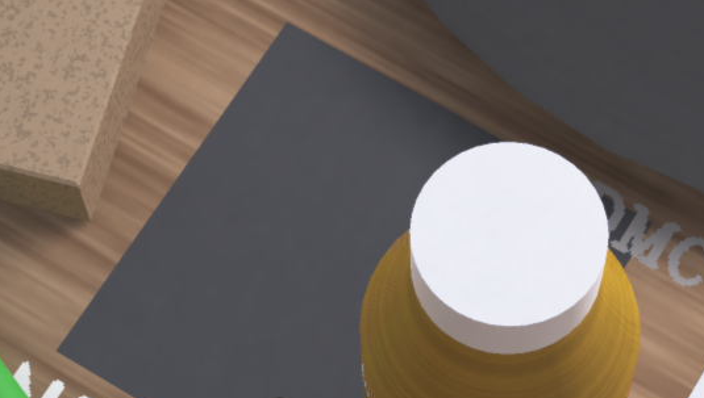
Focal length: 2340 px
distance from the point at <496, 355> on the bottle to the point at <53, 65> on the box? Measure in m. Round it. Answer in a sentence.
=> Going straight from the point at <496, 355> on the bottle to the point at <53, 65> on the box covers 0.17 meters.
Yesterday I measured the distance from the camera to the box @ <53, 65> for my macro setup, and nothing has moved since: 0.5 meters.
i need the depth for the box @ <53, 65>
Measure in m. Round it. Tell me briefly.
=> The camera is separated from the box @ <53, 65> by 0.5 meters.
